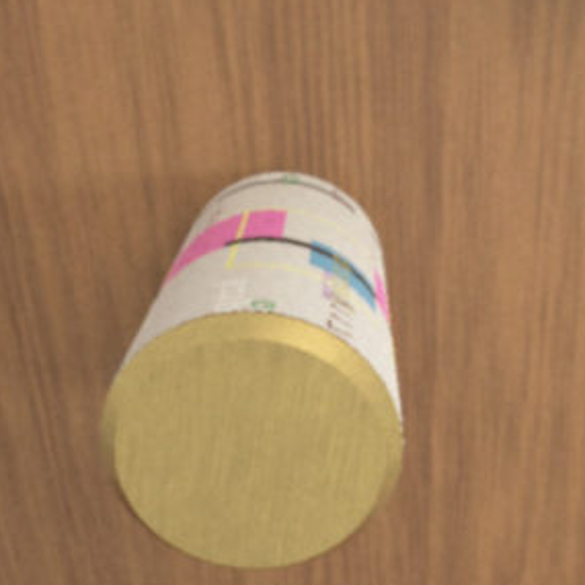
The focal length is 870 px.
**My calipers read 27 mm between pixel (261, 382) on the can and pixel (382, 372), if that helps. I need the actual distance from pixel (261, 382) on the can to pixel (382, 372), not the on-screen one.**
27 mm

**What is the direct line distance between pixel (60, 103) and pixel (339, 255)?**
approximately 116 mm

